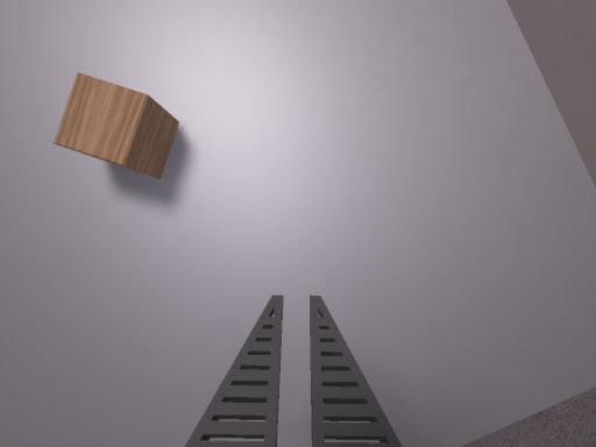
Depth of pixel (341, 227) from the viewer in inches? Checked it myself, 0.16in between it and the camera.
I think there's been a mix-up: it looks like 9in, not 0.16in.
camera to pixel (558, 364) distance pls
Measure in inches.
9in
